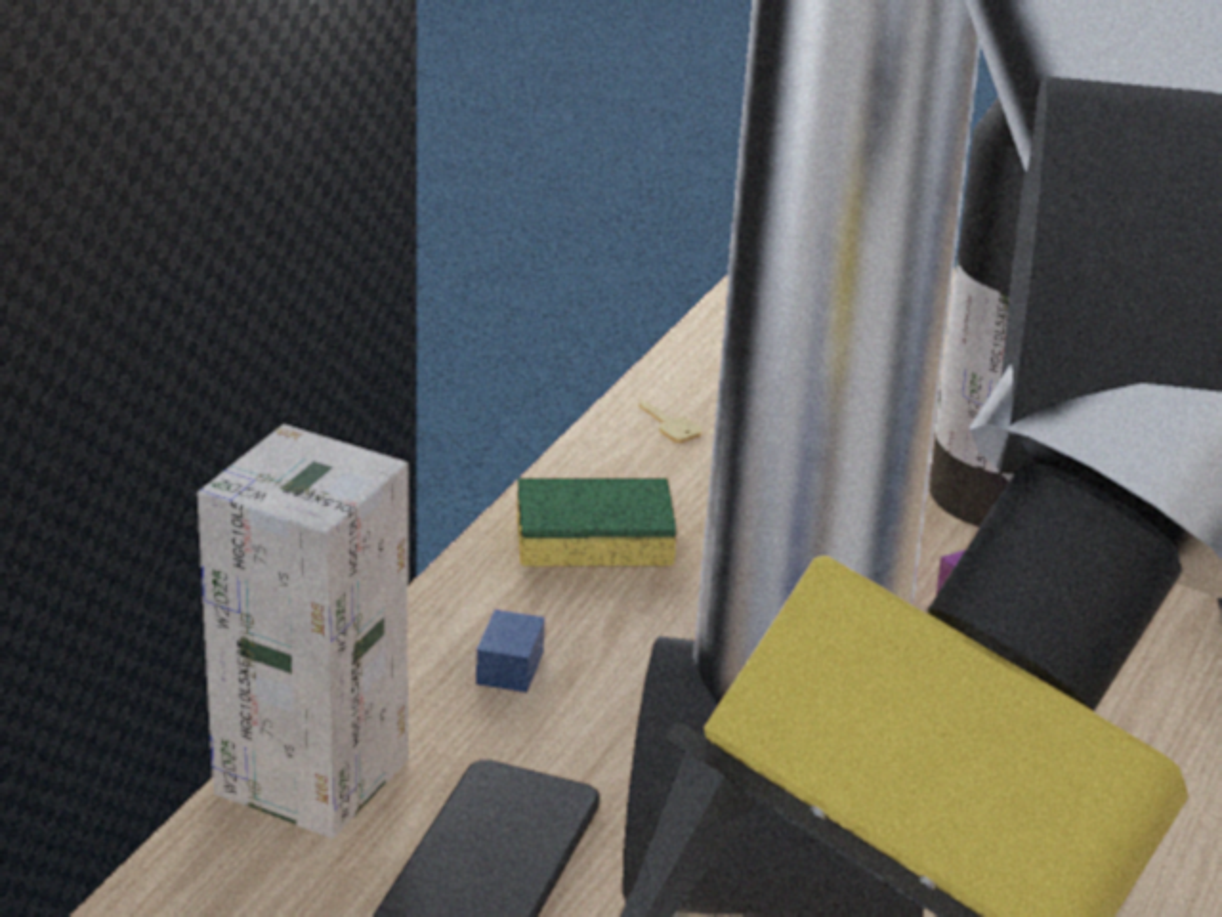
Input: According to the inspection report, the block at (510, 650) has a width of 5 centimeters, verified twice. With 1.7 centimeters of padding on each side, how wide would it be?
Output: It works out to 8.4 centimeters.
